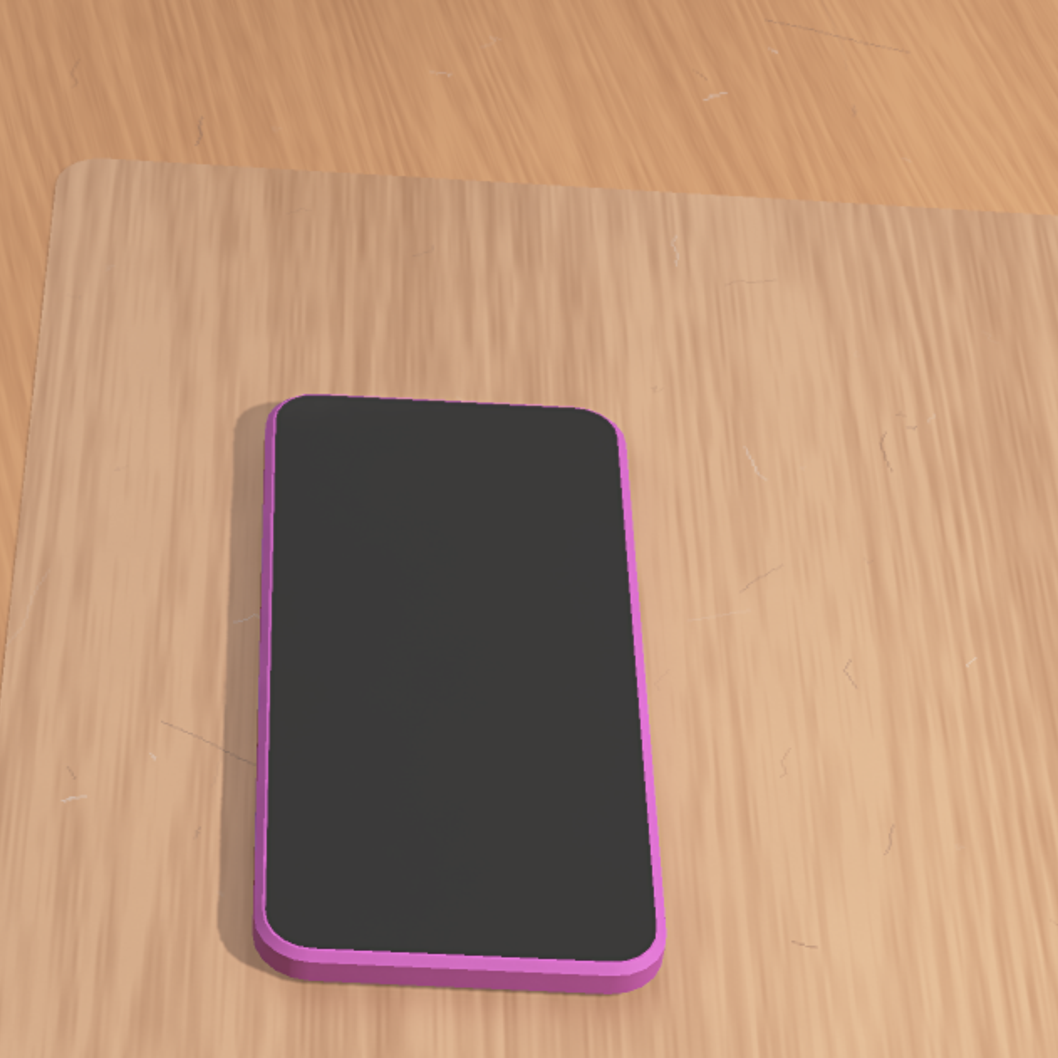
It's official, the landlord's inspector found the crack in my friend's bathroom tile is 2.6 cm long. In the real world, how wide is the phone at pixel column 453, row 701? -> about 7.5 cm
